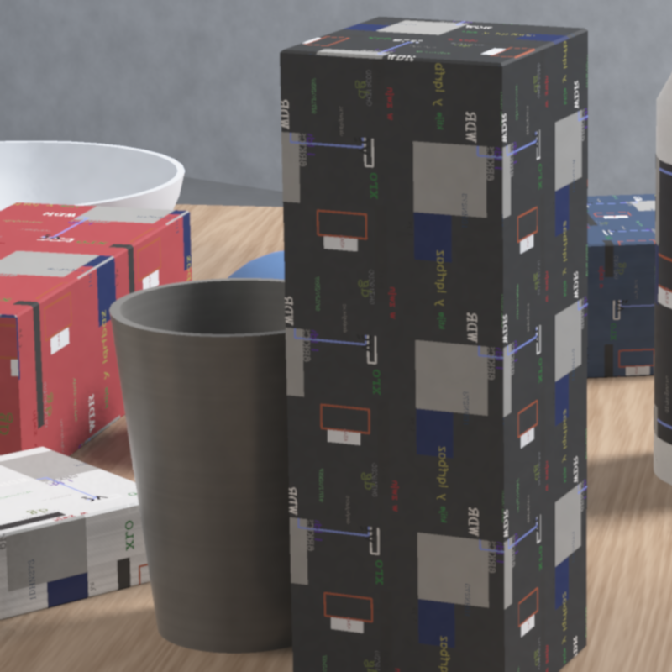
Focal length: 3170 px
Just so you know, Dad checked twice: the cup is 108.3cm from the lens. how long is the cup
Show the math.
Distance from the camera = 108.3 cm (your figure)
Edge pixels: (196, 280), (204, 651)
Apparent size = √((204 − 196)² + (651 − 280)²) = 371 px
Actual size = distance from the camera × apparent size / focal length = 108.3 × 371 / 3170 = 12.7 cm
